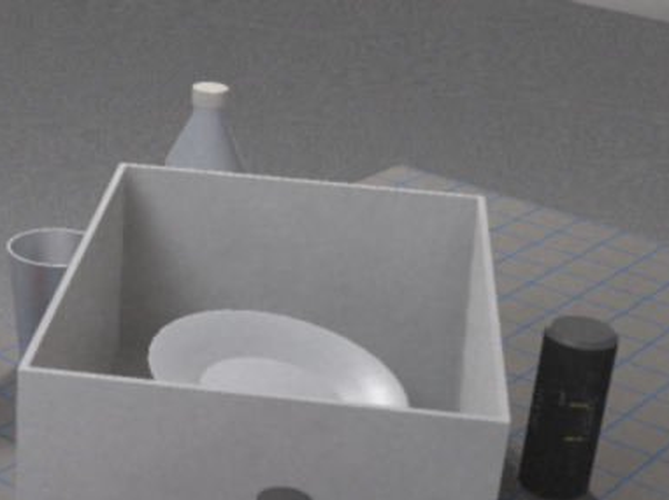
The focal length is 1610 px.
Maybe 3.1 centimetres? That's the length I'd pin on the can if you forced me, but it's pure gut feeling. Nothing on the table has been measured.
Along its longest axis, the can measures 13.9 centimetres.
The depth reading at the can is 117.3 centimetres.
